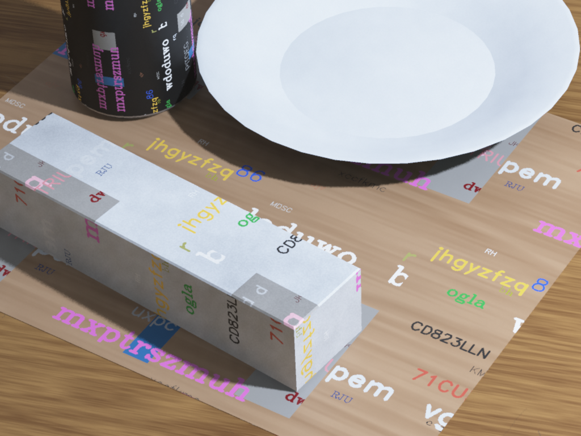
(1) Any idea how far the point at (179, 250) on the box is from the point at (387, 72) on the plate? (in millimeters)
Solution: About 204 millimetres.
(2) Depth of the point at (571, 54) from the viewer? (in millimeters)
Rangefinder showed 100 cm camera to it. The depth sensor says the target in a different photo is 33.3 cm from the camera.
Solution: 1000 millimetres from the camera.
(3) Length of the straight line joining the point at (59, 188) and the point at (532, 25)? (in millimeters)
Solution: It comes to 268 millimetres.
